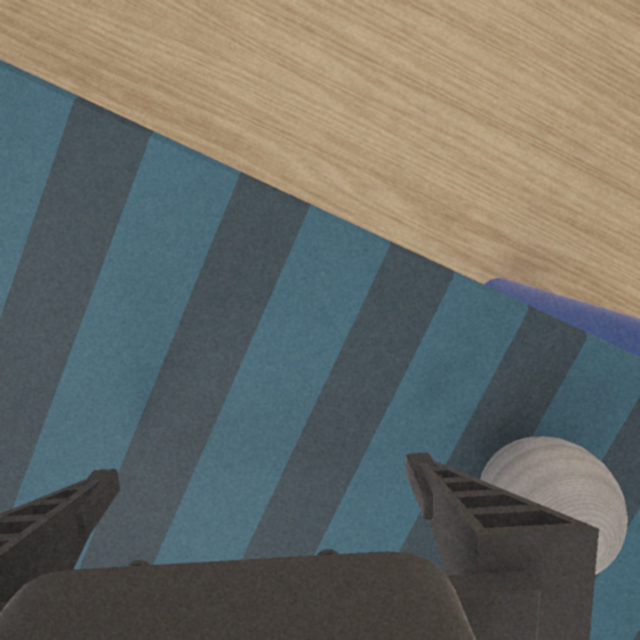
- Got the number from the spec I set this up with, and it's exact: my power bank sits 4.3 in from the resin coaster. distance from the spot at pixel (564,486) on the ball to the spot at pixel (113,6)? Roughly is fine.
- 42 in
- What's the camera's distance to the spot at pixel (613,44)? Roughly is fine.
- 38 in
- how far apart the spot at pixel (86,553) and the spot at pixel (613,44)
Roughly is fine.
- 47 in
